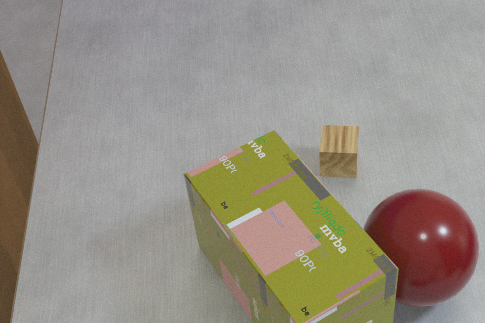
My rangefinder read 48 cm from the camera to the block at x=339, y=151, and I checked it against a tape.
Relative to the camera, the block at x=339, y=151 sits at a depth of 48 cm.
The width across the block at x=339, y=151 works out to 2 cm.
